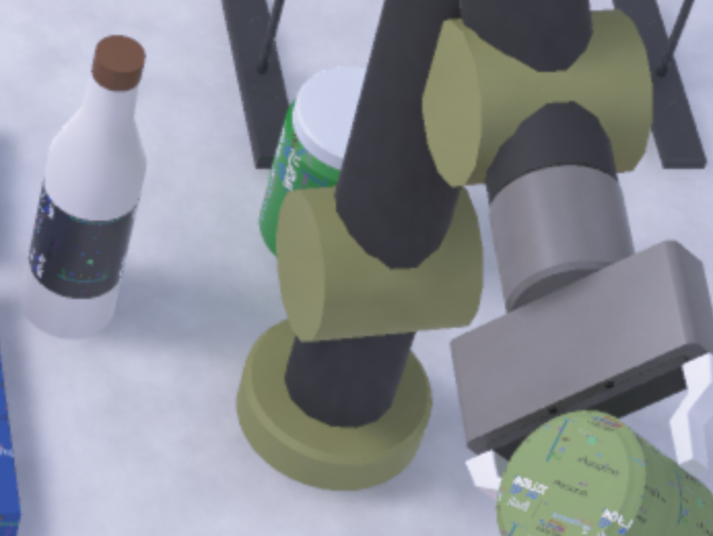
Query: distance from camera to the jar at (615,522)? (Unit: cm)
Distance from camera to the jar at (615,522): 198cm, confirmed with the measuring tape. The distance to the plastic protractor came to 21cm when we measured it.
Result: 198
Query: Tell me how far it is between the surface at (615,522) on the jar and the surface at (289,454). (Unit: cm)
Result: 56
